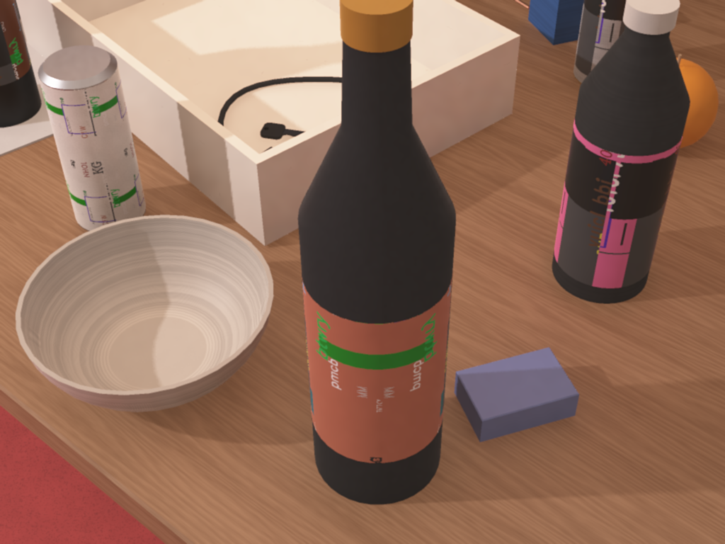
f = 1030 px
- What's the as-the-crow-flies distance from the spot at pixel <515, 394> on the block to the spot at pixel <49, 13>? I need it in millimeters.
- roughly 538 millimeters
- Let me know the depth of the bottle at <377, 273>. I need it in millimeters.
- roughly 469 millimeters
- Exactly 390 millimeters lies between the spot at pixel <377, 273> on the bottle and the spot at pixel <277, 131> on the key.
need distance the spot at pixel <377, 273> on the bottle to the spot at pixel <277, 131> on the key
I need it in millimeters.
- 390 millimeters
